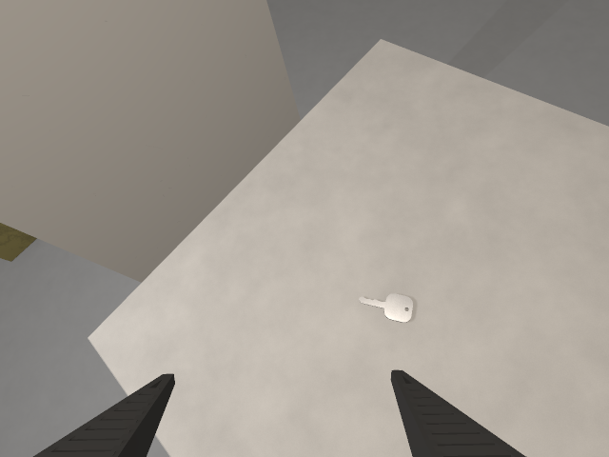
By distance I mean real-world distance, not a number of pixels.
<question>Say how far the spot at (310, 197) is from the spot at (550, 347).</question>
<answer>Around 28 cm</answer>
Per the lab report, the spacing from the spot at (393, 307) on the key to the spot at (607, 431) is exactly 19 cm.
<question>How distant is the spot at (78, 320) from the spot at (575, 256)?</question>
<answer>Around 159 cm</answer>
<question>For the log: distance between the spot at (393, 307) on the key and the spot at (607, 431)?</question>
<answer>19 cm</answer>
